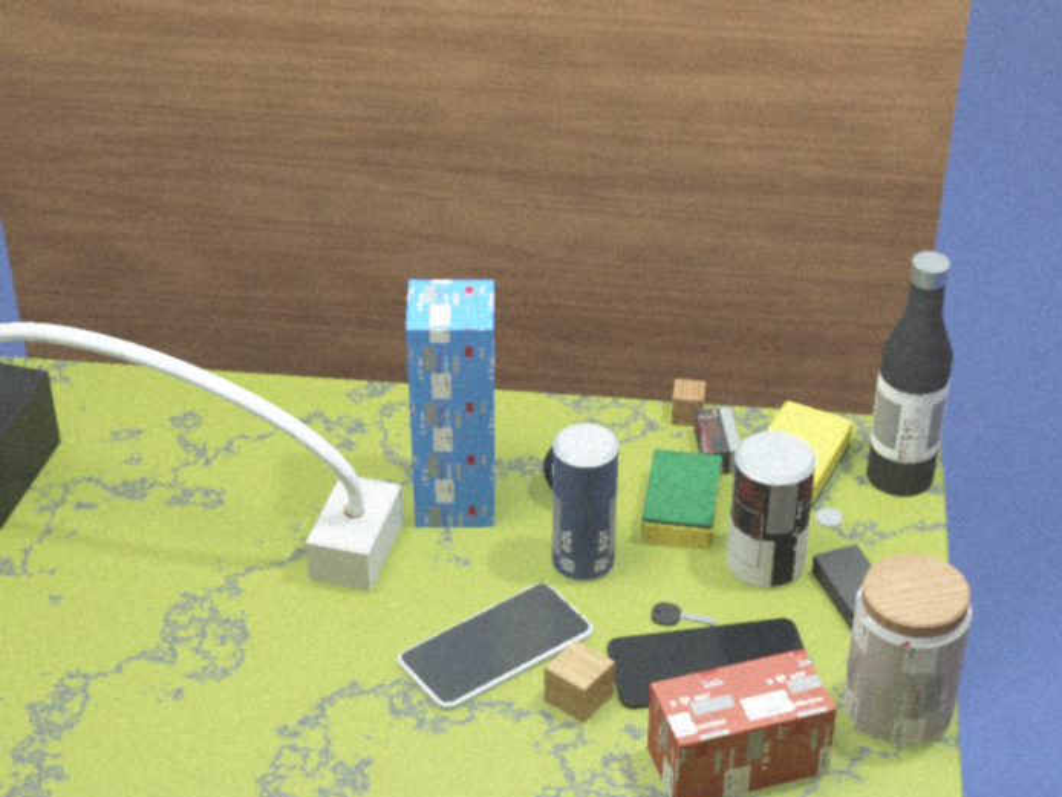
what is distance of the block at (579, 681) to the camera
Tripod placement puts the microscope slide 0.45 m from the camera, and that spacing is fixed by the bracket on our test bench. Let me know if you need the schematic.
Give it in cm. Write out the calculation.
True span ≈ 5.6 cm
Opposite edges: (549, 663), (609, 698)
Span in pixels = √((609 − 549)² + (698 − 663)²) = 69 px
Focal length ≈ 2190 px
Depth = focal length × true span ÷ span in pixels = 2190 × 5.6 ÷ 69 = 177.7 cm
